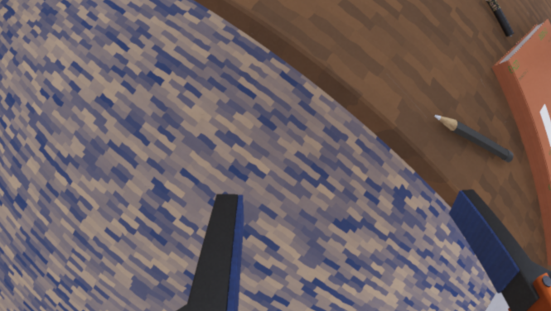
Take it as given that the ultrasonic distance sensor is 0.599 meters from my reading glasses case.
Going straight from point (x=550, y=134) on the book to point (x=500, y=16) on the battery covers 0.125 meters.
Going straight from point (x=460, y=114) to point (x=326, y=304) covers 0.767 meters.
